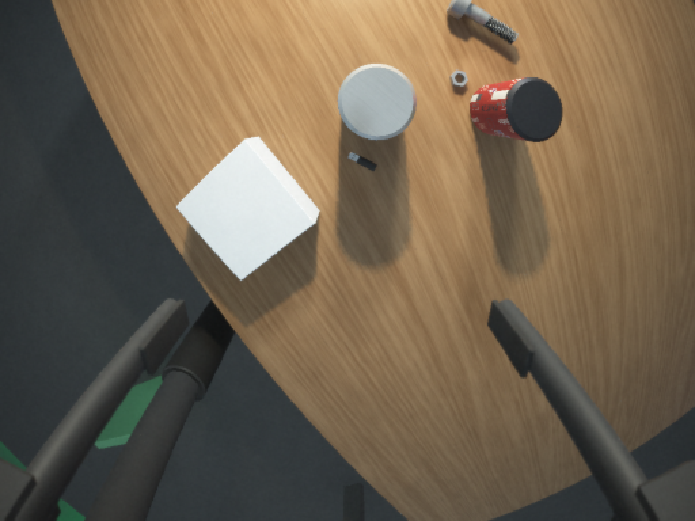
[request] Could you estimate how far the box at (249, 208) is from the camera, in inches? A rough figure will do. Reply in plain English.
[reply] 16 inches from the camera.
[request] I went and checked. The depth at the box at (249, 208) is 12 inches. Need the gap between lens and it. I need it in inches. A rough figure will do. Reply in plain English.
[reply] It's 12 inches away.
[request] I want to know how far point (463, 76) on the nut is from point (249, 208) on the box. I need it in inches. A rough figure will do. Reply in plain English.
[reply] It comes to 9 inches.
